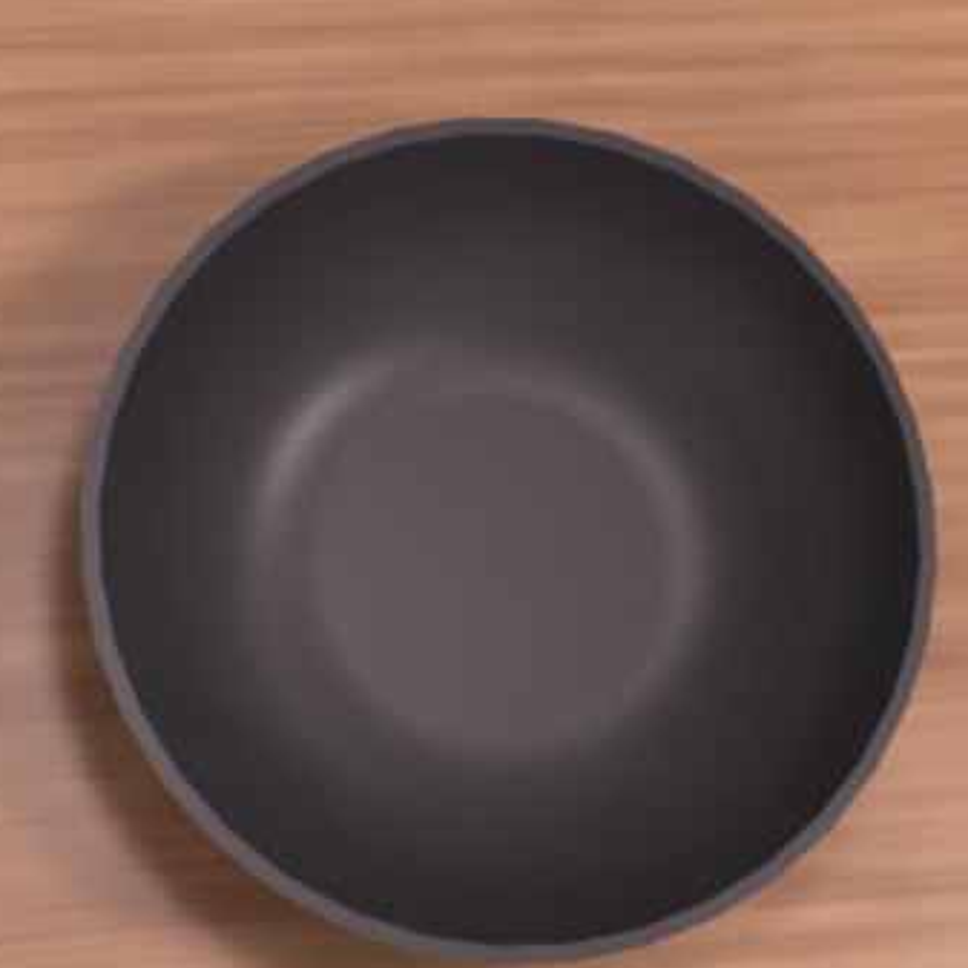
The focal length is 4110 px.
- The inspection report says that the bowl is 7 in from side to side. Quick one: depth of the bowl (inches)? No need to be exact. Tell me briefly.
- 35 in.
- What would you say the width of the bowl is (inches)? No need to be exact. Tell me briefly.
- 7 in
